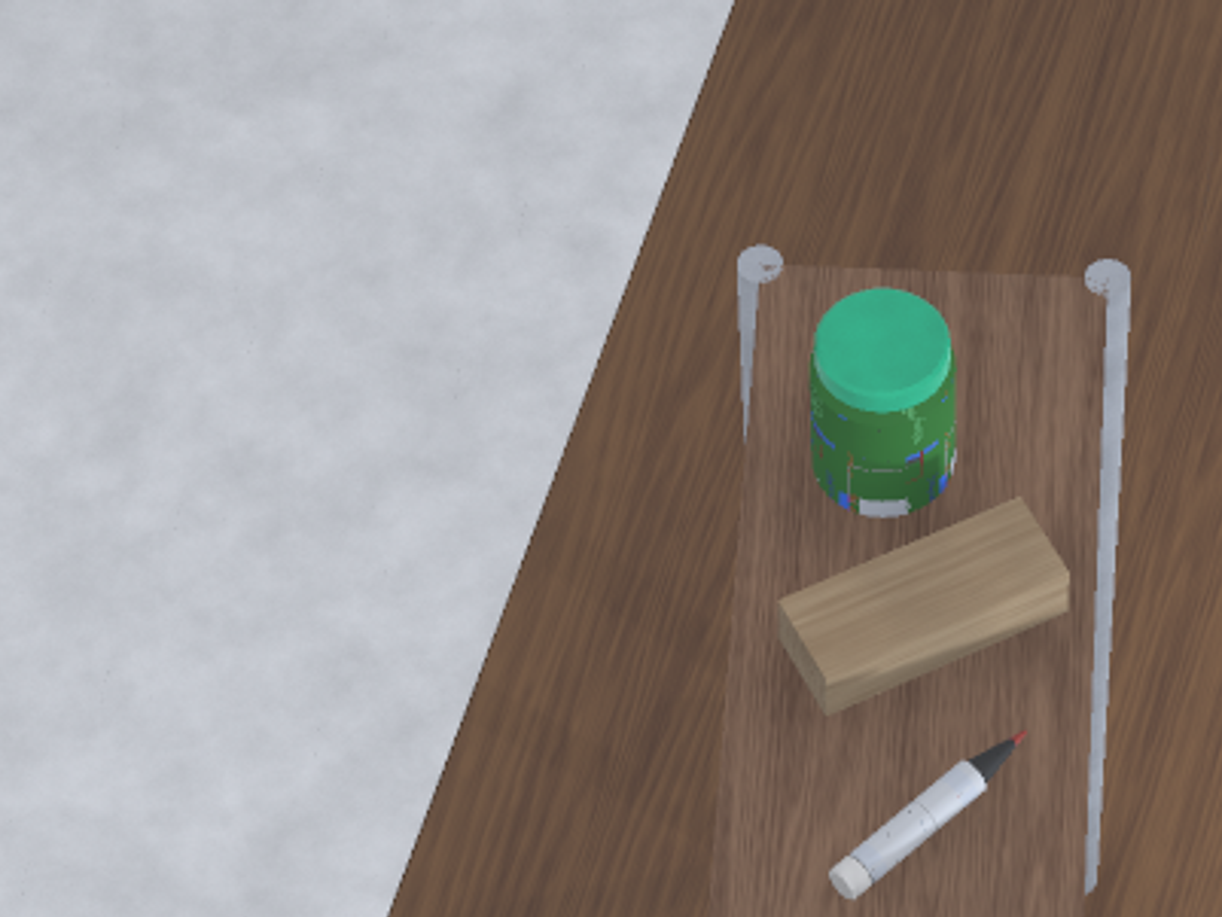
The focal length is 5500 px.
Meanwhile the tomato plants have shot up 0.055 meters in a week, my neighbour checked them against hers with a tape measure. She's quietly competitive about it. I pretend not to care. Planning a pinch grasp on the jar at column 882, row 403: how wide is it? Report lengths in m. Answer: Around 0.06 meters, I'd say.
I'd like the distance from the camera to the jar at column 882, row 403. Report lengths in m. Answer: I'd estimate 2.44 meters.
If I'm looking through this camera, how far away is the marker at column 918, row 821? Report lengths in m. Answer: The camera is 2.41 meters from the marker at column 918, row 821.
